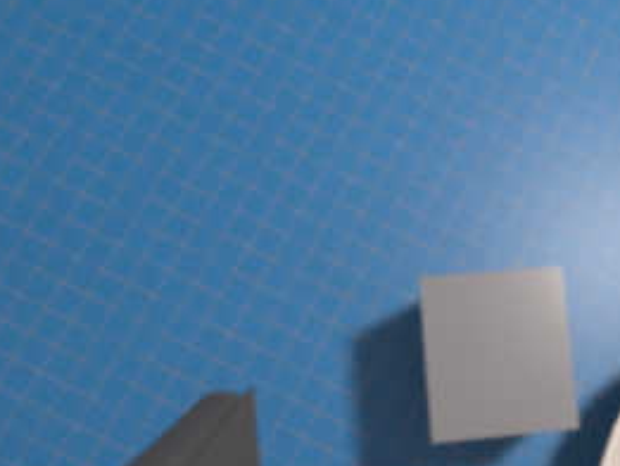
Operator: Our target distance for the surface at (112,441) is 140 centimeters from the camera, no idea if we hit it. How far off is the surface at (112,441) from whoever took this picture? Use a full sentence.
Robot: The camera sees the surface at (112,441) at a depth of 28.5 centimeters.
